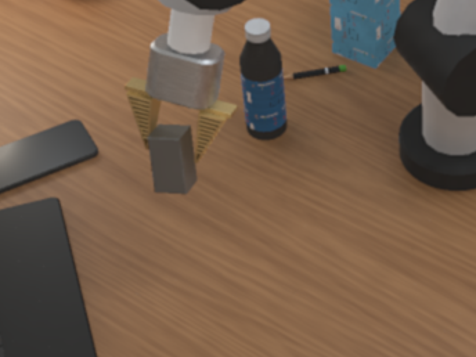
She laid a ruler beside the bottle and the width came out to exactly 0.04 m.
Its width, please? 0.04 m
